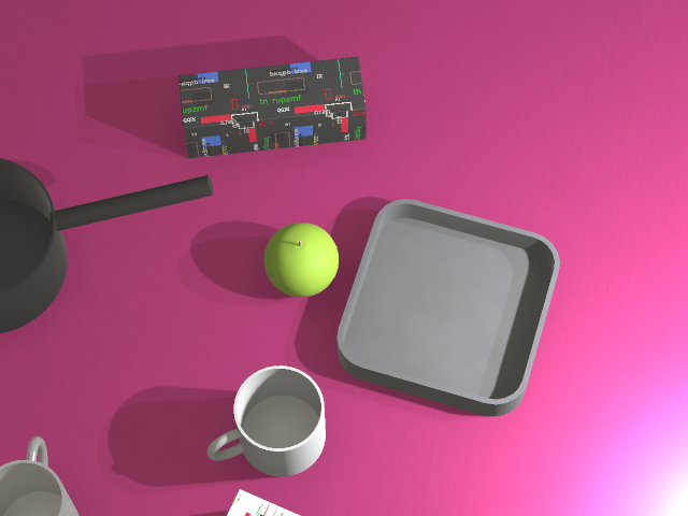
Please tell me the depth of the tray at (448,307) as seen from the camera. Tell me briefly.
Roughly 1.79 m from the viewpoint.

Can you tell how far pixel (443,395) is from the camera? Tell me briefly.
1.72 m, roughly.

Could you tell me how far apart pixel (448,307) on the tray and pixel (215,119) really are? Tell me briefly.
Approximately 0.33 m.

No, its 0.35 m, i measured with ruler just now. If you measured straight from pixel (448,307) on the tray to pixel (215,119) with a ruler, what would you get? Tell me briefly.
It comes to 0.35 m.

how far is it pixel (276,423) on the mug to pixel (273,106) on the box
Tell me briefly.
I get 0.37 m.

